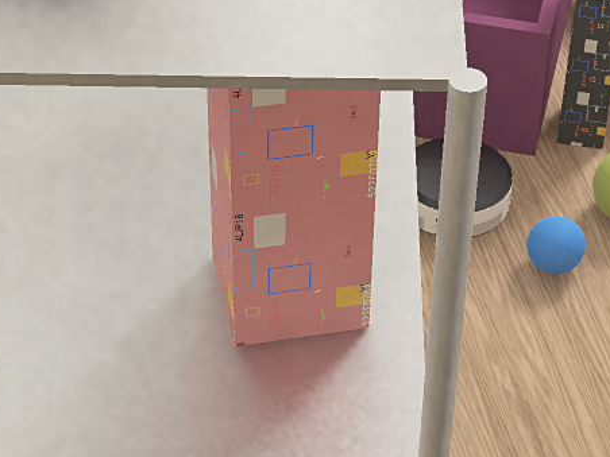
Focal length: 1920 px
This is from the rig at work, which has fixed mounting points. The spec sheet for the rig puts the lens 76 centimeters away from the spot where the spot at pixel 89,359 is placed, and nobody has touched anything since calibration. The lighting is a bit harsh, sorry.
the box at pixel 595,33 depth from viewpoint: 110.6 centimeters
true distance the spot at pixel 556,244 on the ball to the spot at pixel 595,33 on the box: 13.2 centimeters
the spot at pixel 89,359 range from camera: 76 centimeters
